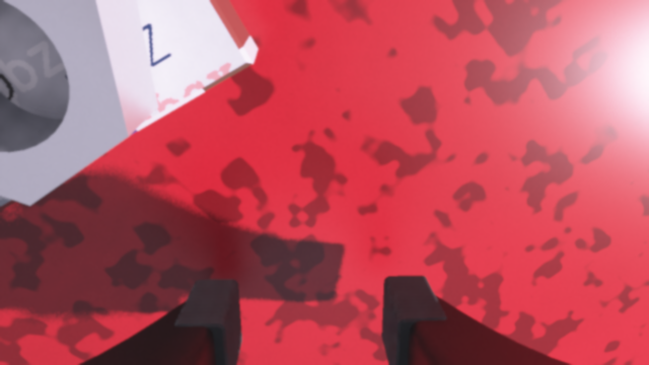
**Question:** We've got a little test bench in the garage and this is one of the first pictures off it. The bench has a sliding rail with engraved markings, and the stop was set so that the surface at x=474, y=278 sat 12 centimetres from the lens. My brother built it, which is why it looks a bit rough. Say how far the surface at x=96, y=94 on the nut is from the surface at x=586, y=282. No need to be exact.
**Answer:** I get 13 centimetres.

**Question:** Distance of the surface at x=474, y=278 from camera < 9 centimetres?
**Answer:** Nope

